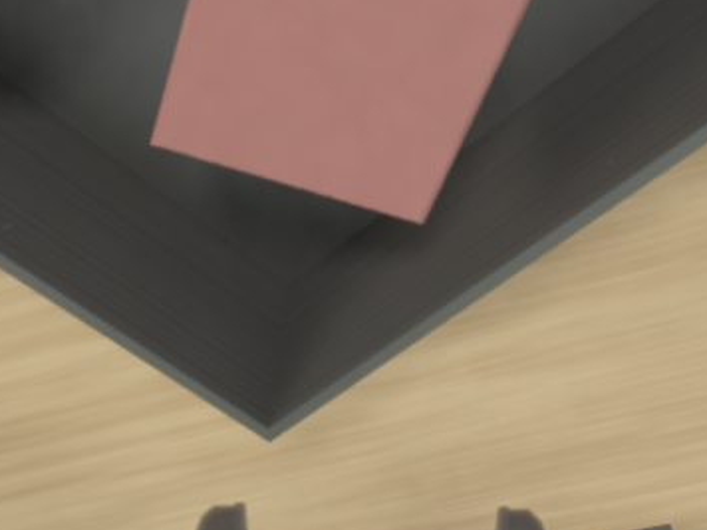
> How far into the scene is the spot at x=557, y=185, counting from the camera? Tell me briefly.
Roughly 8.7 inches.
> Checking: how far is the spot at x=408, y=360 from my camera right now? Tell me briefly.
The camera is 12.1 inches from the spot at x=408, y=360.
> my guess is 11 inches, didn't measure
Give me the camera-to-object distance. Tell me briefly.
The camera is 12.1 inches from the spot at x=408, y=360.
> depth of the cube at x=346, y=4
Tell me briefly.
Maybe 7.1 inches.
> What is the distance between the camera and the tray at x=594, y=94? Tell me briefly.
That's 9 inches.
